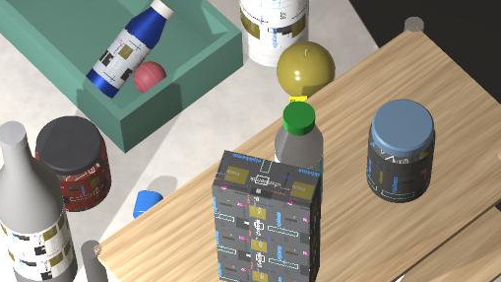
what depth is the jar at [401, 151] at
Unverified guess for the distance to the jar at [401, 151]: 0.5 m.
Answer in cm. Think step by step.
Physical size ≈ 6.2 cm
Endpoints: (368, 149), (433, 153)
Size in pixels = √((433 - 368)² + (153 - 149)²) = 65 px
Focal length ≈ 1770 px
Depth = focal length × physical size / size in pixels = 1770 × 6.2 / 65 = 168.8 cm
